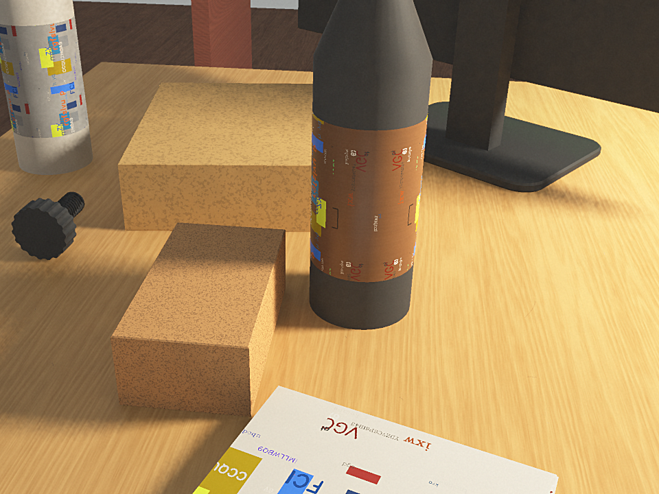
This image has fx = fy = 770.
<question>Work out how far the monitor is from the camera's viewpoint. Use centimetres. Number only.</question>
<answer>75.2</answer>
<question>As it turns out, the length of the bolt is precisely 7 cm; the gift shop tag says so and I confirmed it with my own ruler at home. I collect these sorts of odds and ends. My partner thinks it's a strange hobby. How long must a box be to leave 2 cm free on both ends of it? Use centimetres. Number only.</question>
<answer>11</answer>
